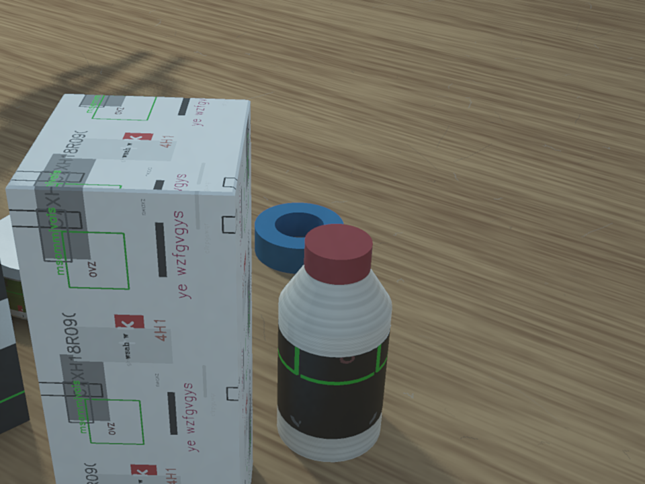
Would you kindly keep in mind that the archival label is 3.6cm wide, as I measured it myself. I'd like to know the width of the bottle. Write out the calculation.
Depth ≈ 40.7 cm
Endpoints: (278, 339), (388, 345)
Apparent span = √((388 − 278)² + (345 − 339)²) = 110 px
Focal length ≈ 890 px
Real span = depth × apparent span ÷ focal length = 40.7 × 110 ÷ 890 = 5.0 cm
